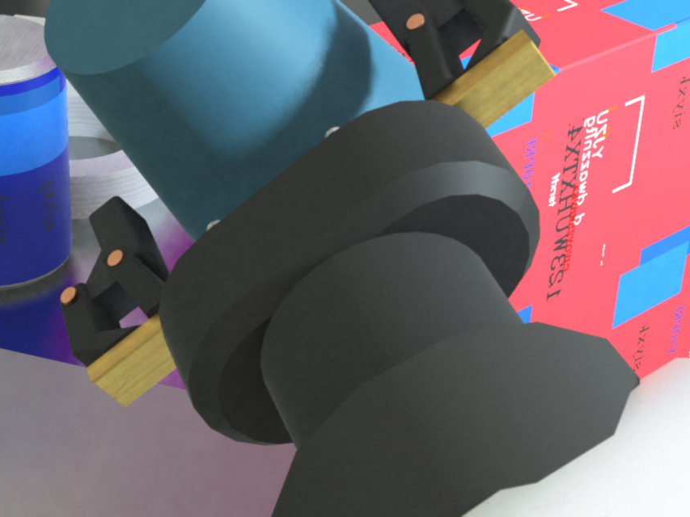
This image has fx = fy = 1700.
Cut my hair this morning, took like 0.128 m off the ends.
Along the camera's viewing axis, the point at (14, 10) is 3.413 m out.
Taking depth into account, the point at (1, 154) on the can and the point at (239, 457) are 0.178 m apart.
